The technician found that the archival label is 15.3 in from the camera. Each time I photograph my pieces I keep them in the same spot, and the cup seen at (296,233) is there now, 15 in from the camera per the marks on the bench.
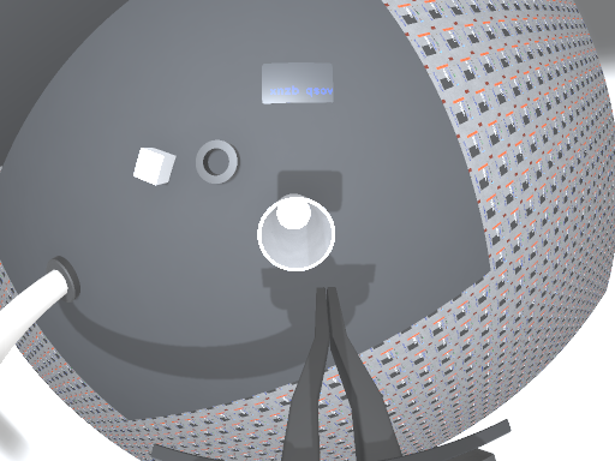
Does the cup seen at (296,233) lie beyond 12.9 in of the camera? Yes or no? Yes
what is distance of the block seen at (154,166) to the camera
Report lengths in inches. 12.2 in
